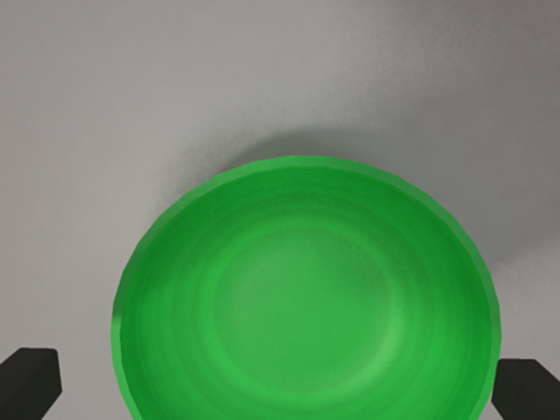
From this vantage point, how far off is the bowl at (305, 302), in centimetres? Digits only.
16.3

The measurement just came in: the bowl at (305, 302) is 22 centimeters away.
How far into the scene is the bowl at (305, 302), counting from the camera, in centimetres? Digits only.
22

